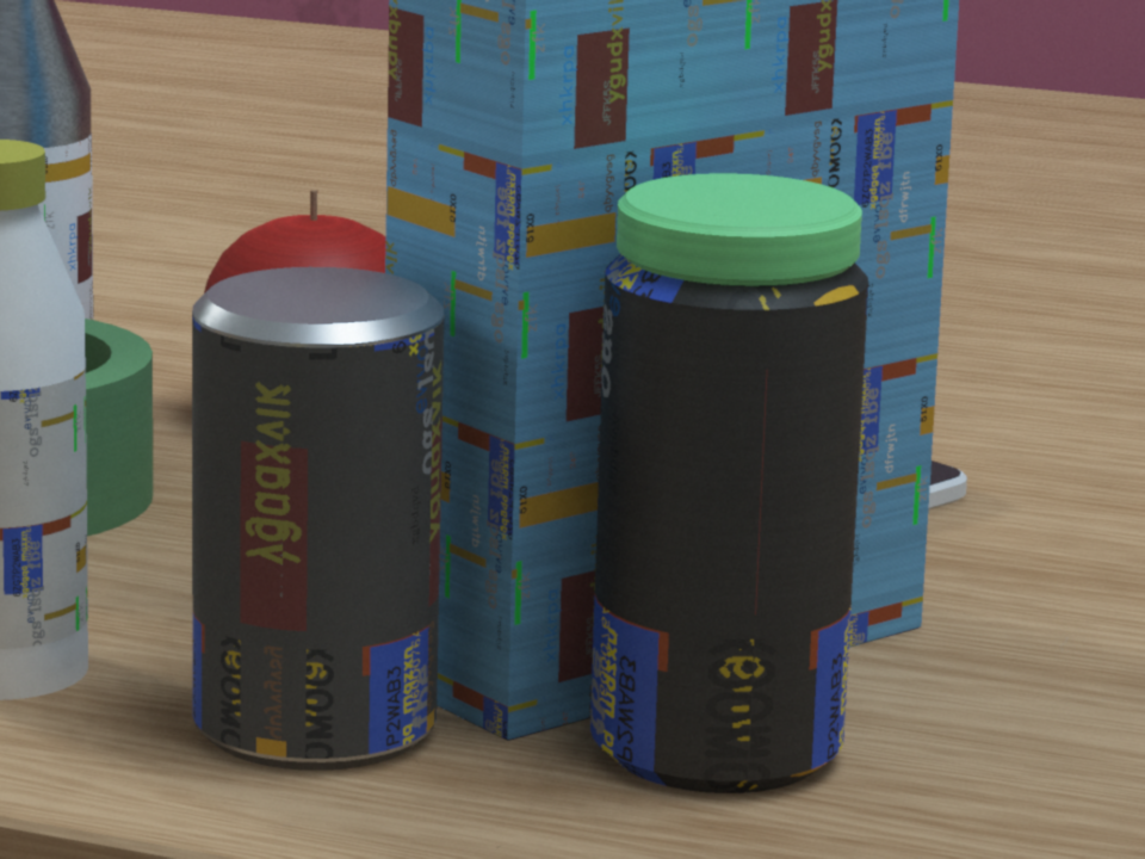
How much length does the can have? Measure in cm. ~13.3 centimetres
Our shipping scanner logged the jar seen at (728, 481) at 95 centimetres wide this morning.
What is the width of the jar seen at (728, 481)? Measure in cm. 95 centimetres can't be right. It looks like about 6.6 centimetres.
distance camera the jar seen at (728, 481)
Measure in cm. ~92.3 centimetres
